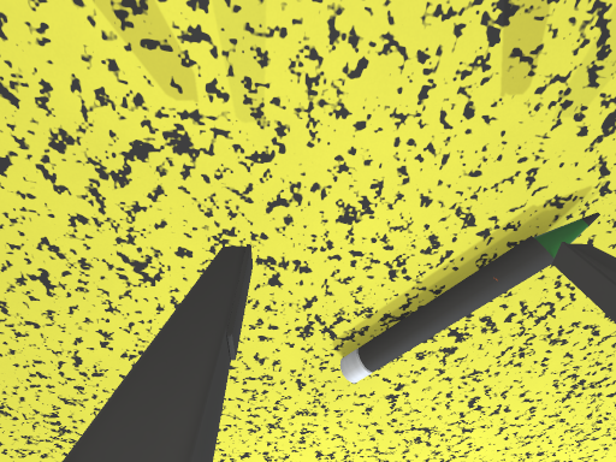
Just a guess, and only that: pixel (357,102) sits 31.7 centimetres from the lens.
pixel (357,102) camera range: 10.3 centimetres
